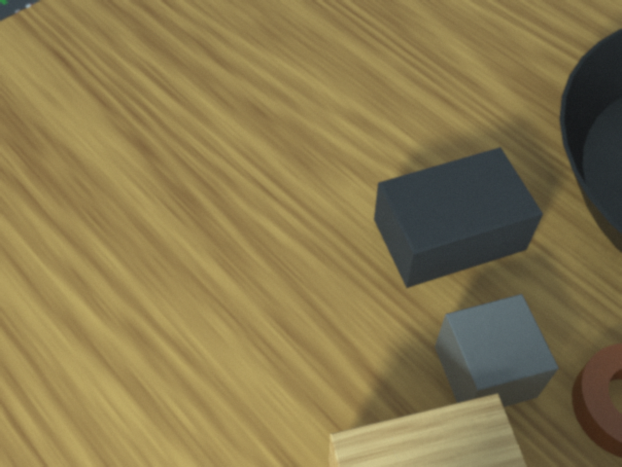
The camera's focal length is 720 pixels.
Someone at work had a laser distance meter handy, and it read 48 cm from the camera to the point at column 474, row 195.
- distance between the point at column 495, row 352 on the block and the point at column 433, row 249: 8 cm
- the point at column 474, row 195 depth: 48 cm
